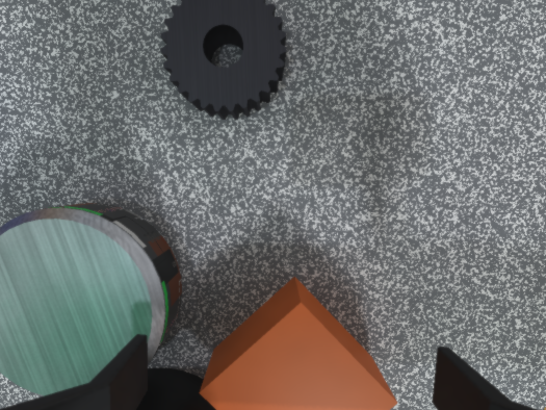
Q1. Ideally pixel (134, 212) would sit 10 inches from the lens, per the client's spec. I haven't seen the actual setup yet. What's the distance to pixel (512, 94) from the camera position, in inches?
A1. 6.2 inches

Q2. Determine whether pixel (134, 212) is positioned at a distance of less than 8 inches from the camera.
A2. yes

